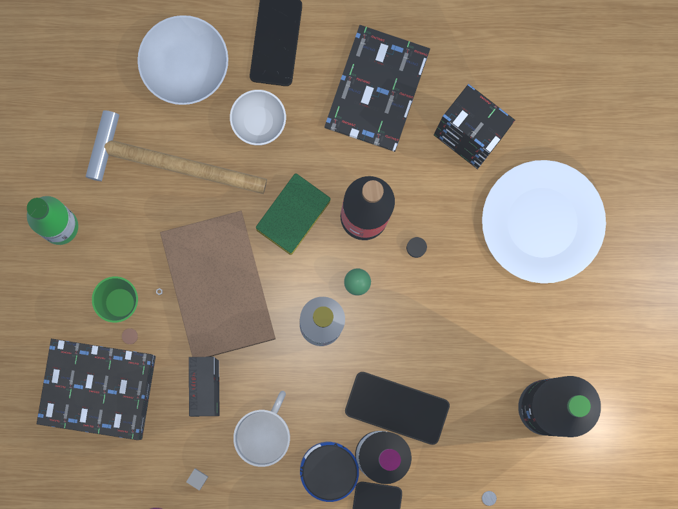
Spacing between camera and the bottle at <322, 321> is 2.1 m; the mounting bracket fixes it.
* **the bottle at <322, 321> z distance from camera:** 2.1 m
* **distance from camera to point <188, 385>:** 2.3 m
